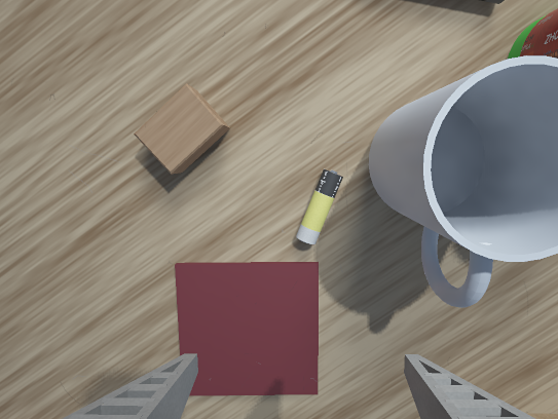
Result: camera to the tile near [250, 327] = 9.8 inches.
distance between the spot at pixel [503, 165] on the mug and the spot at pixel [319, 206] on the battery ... 4.2 inches
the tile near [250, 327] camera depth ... 9.8 inches
